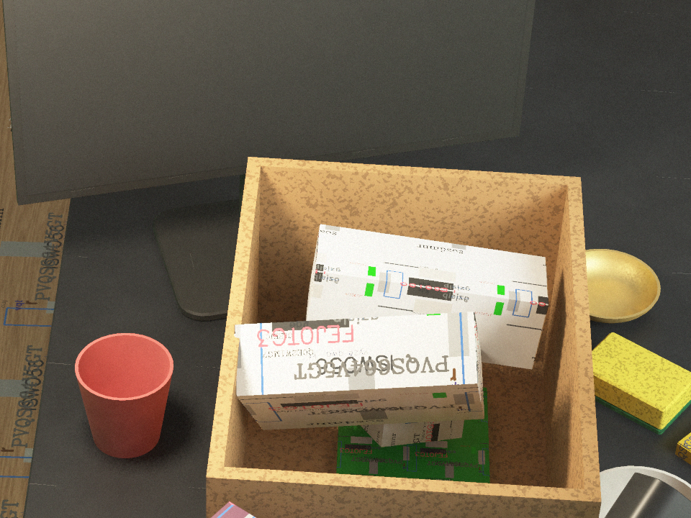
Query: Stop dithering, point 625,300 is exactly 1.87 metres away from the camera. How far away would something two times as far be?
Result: 3.74 metres
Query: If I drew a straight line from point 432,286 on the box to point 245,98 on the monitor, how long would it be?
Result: ~0.27 metres
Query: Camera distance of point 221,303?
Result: ~1.84 metres
